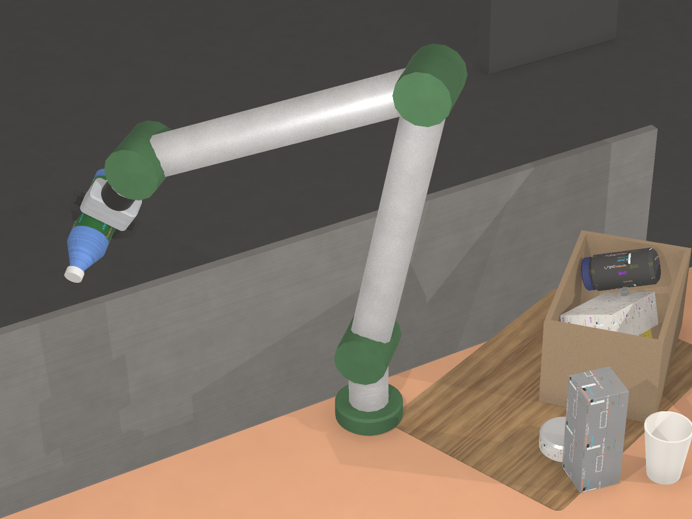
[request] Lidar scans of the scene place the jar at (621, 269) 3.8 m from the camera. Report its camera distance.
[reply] 3.8 m
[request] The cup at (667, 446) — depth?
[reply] About 3.38 m
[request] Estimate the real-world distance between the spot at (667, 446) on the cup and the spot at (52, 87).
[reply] About 4.88 m
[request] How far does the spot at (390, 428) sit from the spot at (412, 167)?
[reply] About 0.71 m
